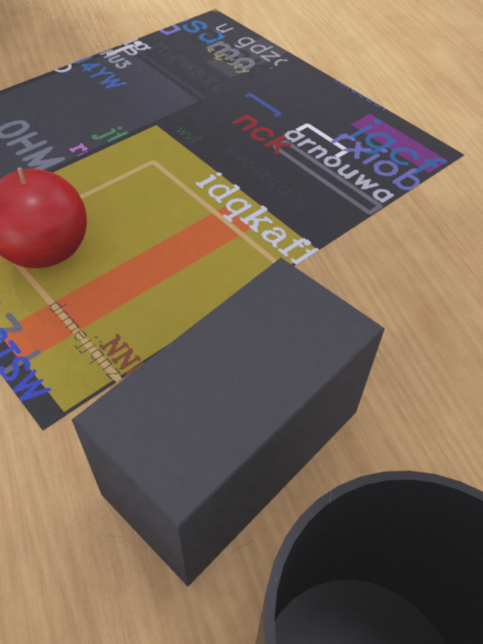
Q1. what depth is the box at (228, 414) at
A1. 24.8 centimeters.

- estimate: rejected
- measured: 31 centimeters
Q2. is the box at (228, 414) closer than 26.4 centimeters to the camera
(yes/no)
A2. No.

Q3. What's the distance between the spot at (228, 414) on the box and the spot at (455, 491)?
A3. 11.6 centimeters.

